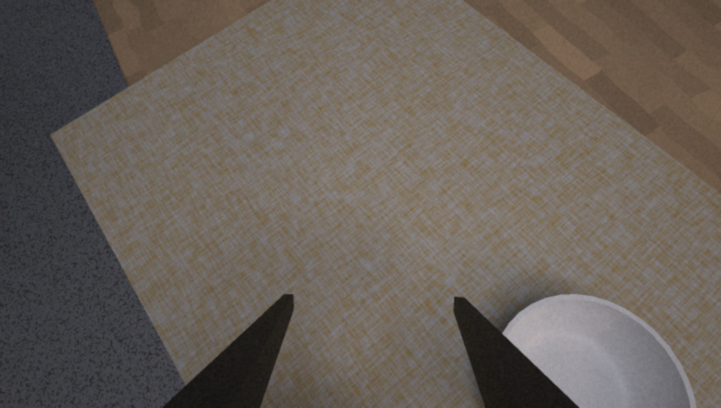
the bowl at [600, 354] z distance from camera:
235 millimetres.
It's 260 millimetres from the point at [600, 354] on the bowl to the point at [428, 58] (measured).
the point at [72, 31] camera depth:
1552 millimetres.
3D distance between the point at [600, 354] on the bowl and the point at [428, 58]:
260 millimetres.
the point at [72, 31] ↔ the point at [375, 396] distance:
1959 millimetres.
